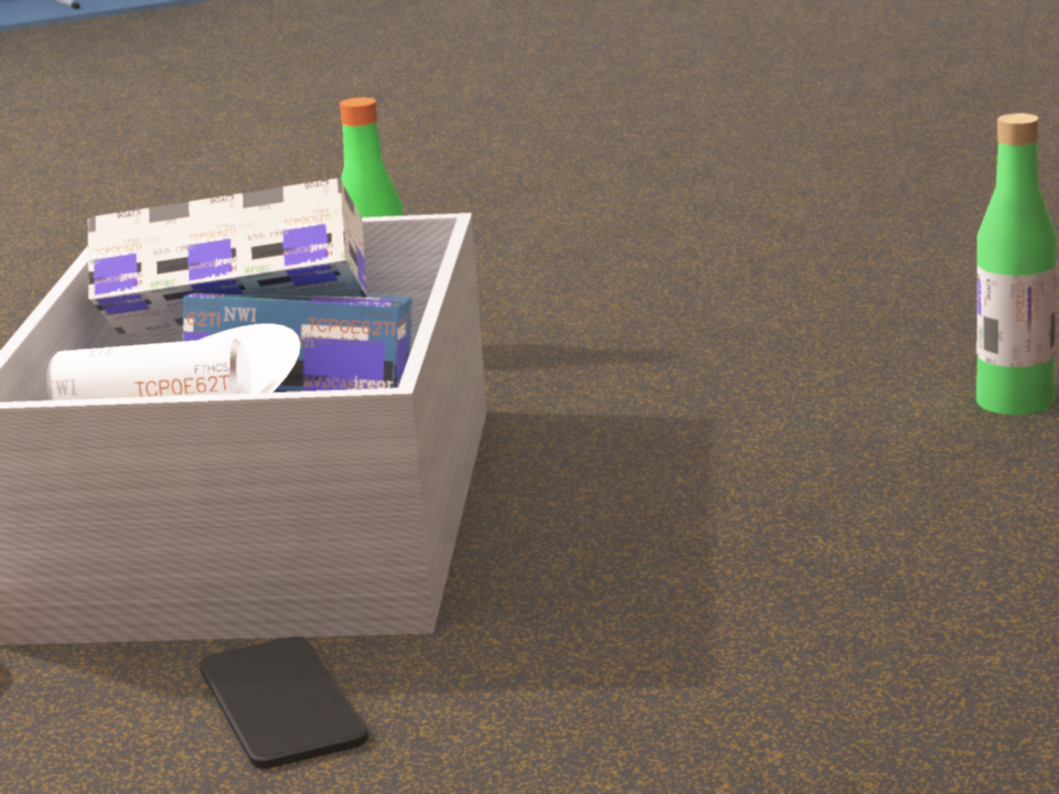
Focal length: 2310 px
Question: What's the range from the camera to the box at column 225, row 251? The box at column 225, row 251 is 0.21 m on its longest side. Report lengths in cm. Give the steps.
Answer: Physical size ≈ 21.0 cm, as given
Endpoints: (88, 277), (362, 236)
Size in pixels = √((362 − 88)² + (277 − 236)²) = 277 px
Distance = focal length × physical size / size in pixels = 2310 × 21.0 / 277 = 175.1 cm
